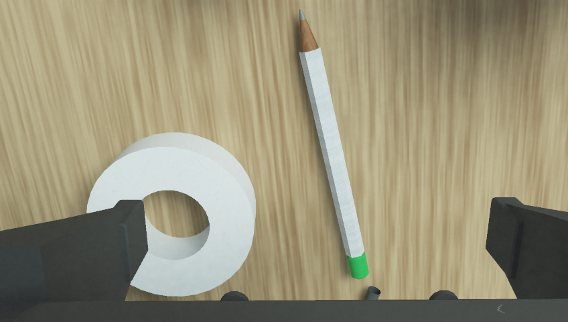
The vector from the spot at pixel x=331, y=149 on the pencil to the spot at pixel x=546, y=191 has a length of 9.9 centimeters.
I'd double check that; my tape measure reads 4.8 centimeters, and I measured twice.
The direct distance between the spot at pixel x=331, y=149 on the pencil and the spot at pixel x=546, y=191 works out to 4.8 centimeters.
